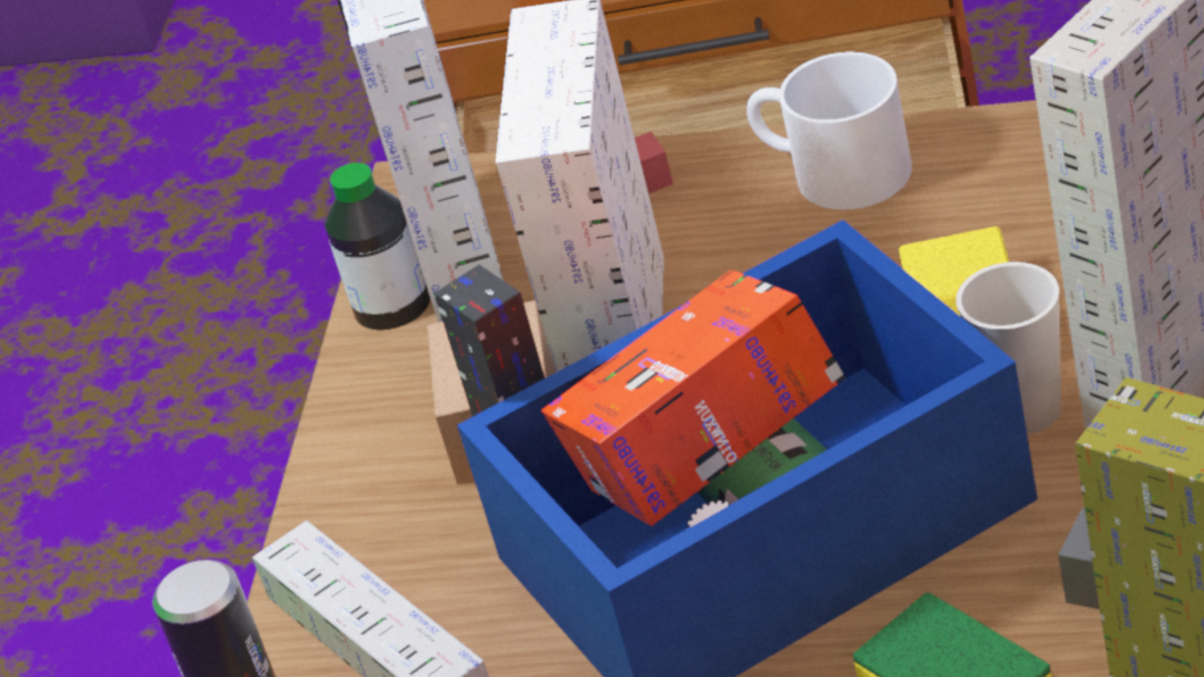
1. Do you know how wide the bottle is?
6cm
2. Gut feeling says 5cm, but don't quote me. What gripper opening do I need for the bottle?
6cm
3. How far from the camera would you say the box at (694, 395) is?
189cm
